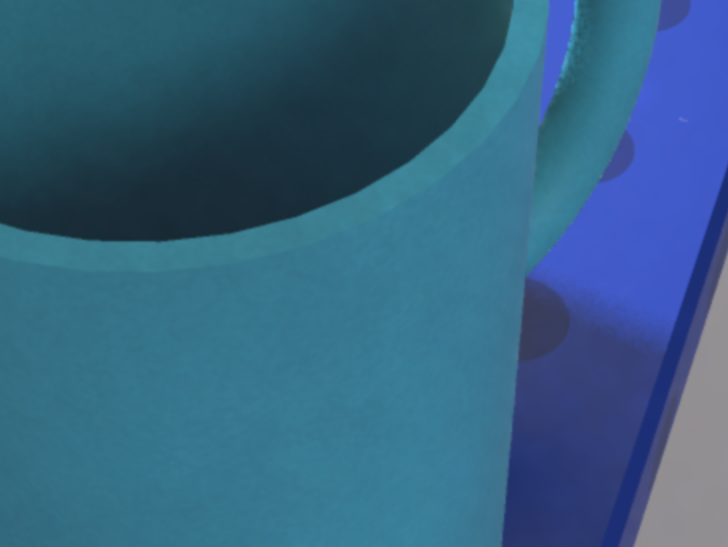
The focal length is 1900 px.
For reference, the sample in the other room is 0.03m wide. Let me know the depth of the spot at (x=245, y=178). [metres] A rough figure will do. 0.23m
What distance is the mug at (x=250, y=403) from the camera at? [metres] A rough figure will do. 0.16m
